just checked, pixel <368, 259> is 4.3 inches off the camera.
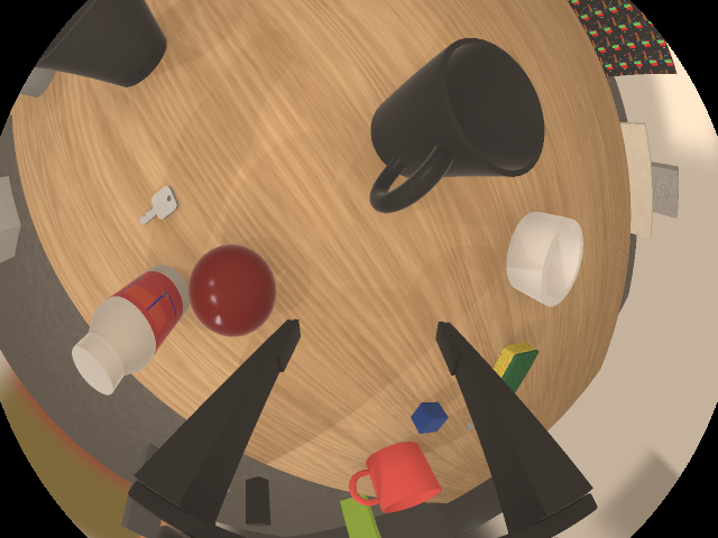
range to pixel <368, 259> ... 4.3 inches
